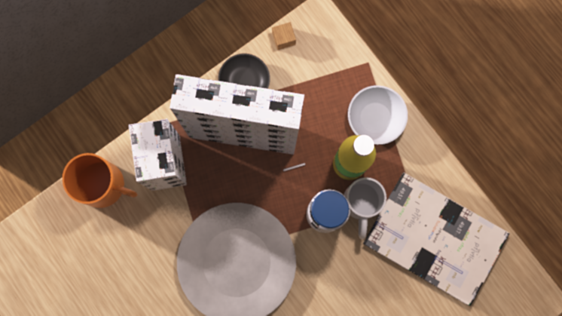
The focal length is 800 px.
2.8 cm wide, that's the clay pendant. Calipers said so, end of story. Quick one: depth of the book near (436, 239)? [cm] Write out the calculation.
Real size ≈ 14.6 cm
Edges: (416, 274), (457, 203)
Size in the image = √((457 - 416)² + (274 - 203)²) = 82 px
Distance = focal length × real size / size in the image = 800 × 14.6 / 82 = 142.4 cm
